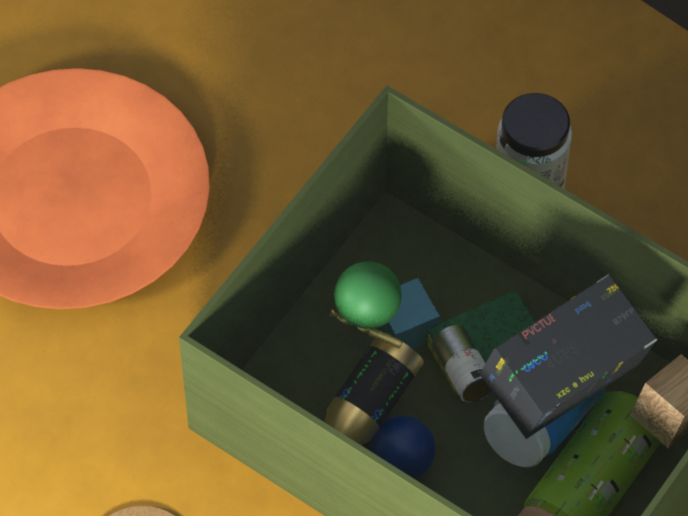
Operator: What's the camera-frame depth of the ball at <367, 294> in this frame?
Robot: 2.35 m
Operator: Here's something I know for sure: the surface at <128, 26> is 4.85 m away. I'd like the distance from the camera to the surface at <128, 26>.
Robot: 4.85 m
